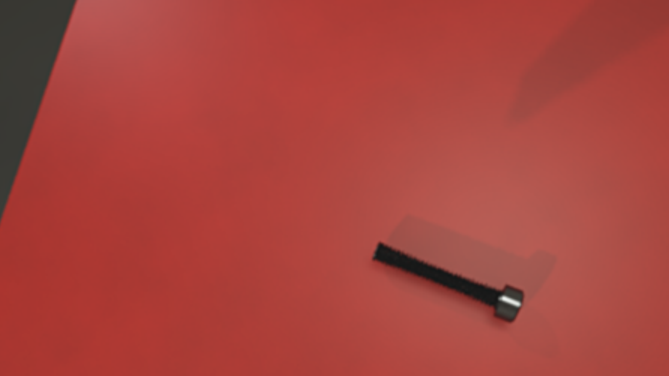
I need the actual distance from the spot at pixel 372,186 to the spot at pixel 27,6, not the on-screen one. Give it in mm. 1394 mm
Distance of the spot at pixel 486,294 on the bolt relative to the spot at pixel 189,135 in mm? 132 mm
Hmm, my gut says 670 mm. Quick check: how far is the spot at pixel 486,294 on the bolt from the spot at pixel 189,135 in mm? 132 mm
